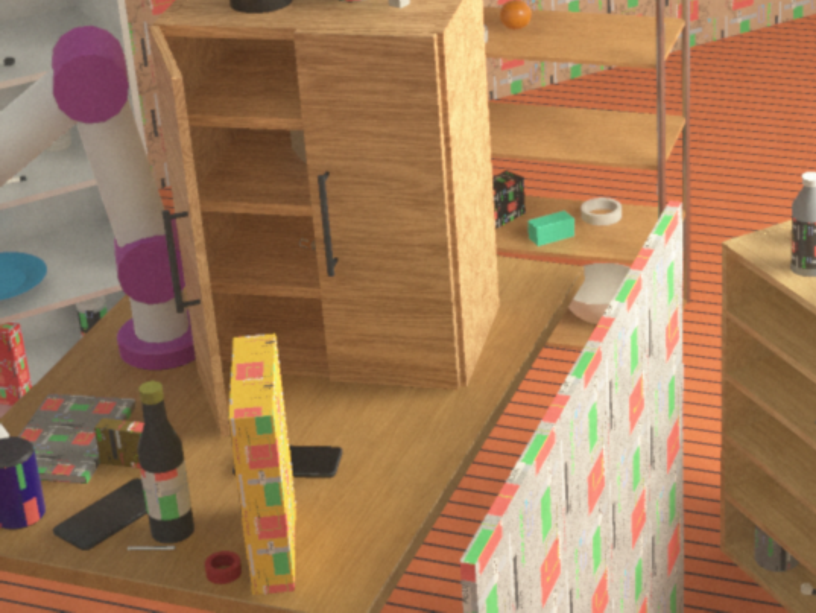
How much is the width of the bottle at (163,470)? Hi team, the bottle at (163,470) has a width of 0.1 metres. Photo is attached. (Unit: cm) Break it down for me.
Real size ≈ 10.0 cm (your figure)
There's nothing to calculate: the width is 10.0 cm.
